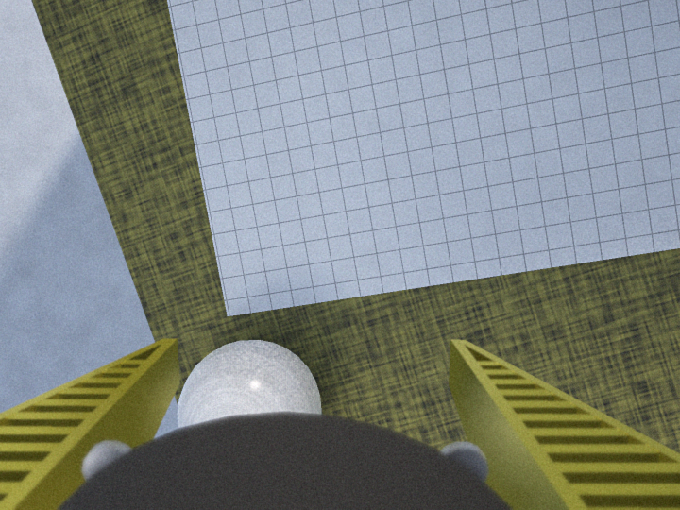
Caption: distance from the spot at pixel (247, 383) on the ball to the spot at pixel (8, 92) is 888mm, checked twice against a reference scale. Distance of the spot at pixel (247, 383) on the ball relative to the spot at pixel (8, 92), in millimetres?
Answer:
888mm
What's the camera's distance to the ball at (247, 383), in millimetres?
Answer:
about 166mm
